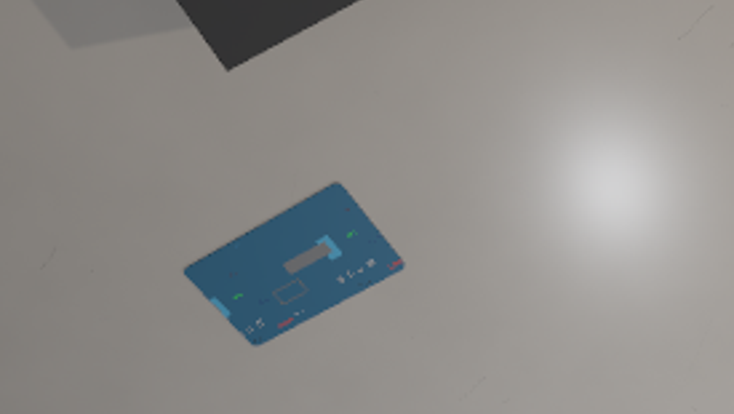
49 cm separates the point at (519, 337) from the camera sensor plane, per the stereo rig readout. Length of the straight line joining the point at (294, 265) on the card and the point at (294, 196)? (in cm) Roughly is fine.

4

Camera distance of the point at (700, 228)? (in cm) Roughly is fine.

45

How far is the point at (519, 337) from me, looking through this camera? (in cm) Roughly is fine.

49

